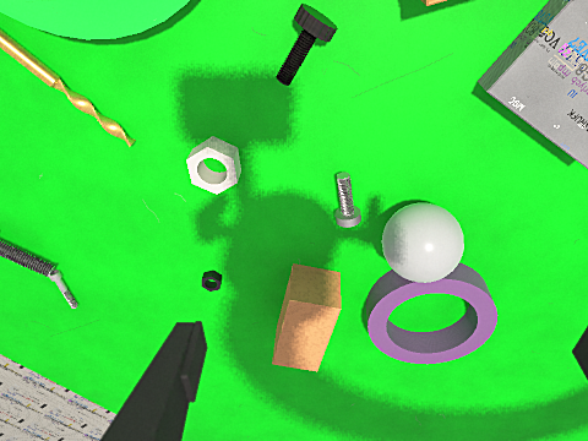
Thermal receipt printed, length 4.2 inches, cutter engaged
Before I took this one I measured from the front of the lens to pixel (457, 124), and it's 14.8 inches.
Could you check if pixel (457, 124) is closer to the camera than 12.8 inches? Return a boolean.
false
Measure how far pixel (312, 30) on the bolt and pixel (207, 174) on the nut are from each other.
Between pixel (312, 30) on the bolt and pixel (207, 174) on the nut, the distance is 6.7 inches.
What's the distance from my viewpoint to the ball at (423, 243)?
Relative to the camera, the ball at (423, 243) sits at a depth of 14.6 inches.
